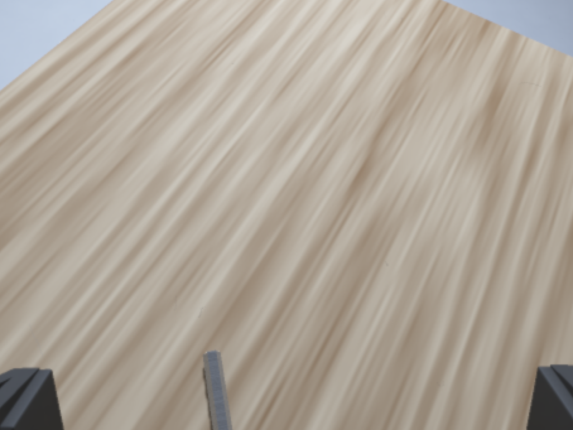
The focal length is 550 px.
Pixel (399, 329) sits 24.8 centimetres from the camera.
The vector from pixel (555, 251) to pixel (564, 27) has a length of 146.5 centimetres.
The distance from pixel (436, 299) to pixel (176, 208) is 13.2 centimetres.
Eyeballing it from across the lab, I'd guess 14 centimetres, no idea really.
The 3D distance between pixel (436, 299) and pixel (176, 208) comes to 13.2 centimetres.
